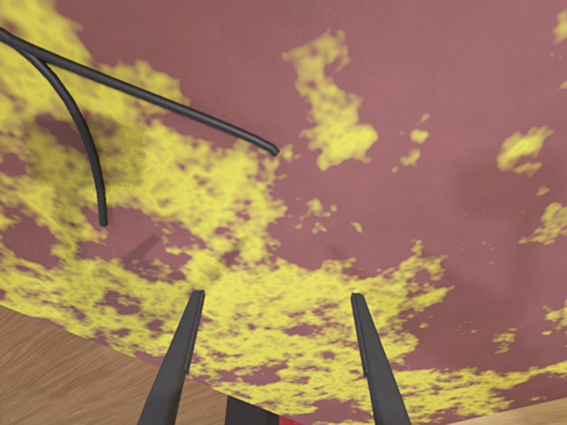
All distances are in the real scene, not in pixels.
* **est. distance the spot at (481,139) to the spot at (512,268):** 153mm
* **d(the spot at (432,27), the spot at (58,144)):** 230mm
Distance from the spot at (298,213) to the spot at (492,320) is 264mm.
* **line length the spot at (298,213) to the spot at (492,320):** 264mm
